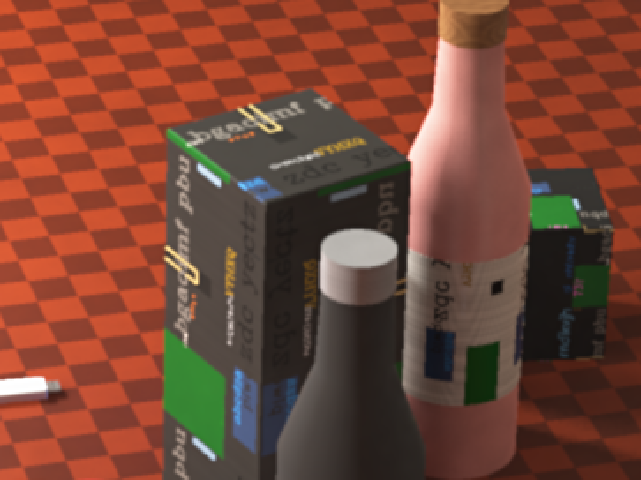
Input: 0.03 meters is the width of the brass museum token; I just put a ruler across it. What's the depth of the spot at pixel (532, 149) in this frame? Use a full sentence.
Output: The distance between the lens and the spot at pixel (532, 149) is 2.22 meters.
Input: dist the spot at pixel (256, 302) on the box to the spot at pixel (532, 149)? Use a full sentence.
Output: The segment joining the spot at pixel (256, 302) on the box and the spot at pixel (532, 149) has a length of 0.47 meters.
